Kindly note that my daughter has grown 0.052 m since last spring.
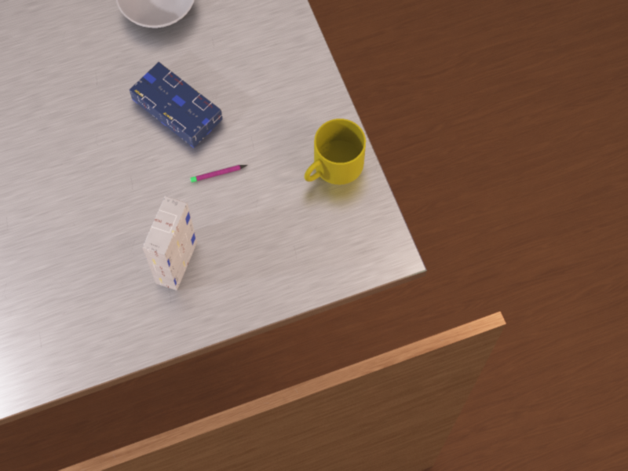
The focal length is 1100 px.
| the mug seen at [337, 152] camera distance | 1.99 m |
